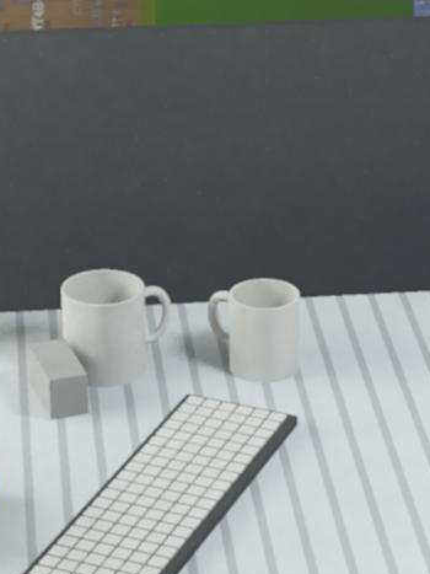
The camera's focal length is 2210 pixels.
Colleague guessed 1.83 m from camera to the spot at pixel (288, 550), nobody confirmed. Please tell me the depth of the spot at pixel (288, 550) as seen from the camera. 2.13 m.
